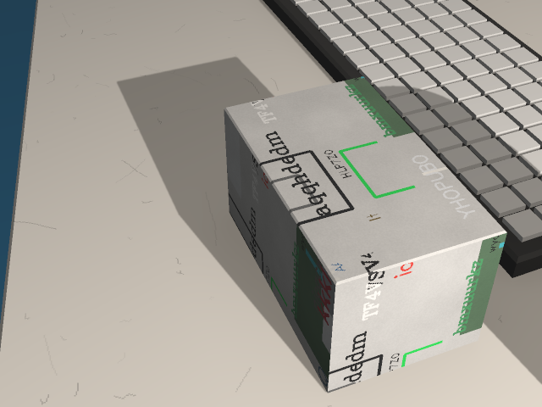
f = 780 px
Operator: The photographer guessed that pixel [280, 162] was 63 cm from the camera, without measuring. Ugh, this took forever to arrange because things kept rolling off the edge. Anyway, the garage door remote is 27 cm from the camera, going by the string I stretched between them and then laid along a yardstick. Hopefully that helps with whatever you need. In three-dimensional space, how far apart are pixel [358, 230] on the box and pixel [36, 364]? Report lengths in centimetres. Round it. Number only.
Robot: 15
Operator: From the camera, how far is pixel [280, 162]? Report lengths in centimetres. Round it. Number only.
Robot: 34
